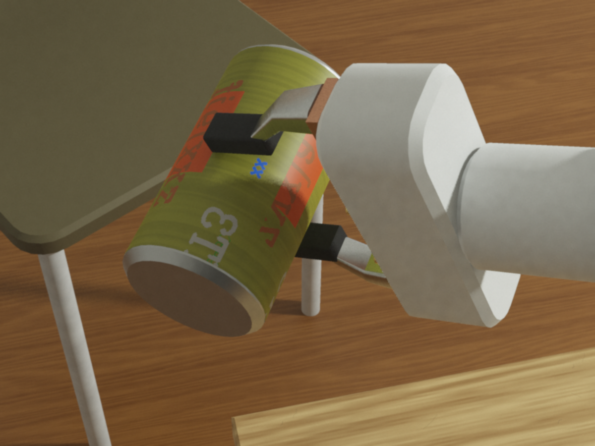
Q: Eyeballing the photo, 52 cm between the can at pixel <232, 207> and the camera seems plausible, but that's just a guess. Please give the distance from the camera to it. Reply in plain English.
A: 43.9 cm from the camera.
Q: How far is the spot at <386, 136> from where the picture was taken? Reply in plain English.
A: Approximately 37.8 cm.
